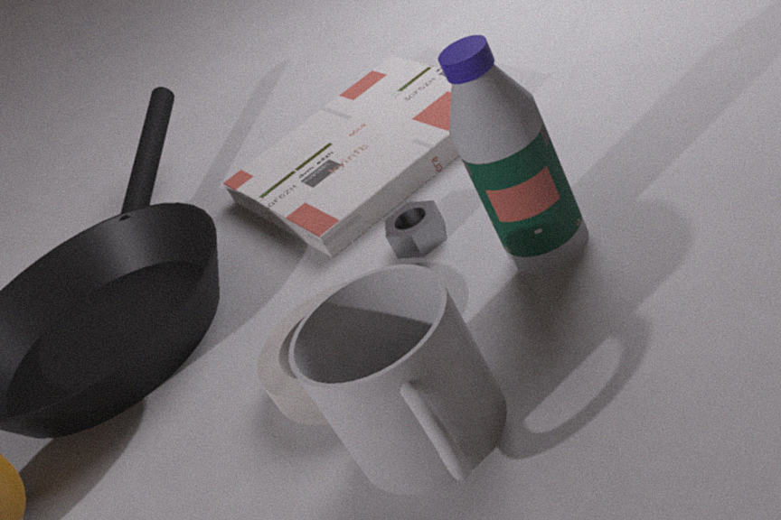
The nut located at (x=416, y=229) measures 1.6 inches across.
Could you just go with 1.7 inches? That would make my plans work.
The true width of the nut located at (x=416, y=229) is 1.6 inches.
